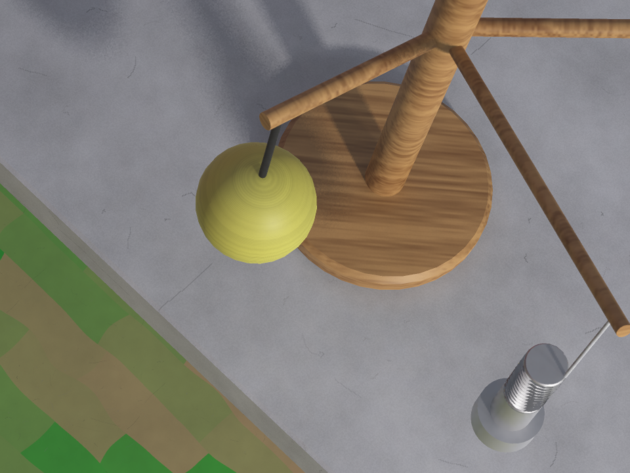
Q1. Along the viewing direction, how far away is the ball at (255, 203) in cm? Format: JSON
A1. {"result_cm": 87.4}

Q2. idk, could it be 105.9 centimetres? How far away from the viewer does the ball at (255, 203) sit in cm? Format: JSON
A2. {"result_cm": 87.4}

